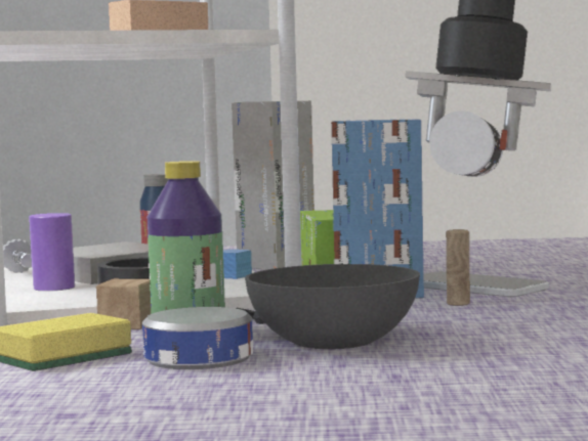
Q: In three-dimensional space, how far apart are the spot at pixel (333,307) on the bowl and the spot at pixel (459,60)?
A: 250 mm
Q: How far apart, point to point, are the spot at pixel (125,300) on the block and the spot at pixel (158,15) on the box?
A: 428 mm
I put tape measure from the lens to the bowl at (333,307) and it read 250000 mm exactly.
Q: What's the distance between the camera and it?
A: It looks closer to 958 mm, so I'd double-check that 250000 mm.
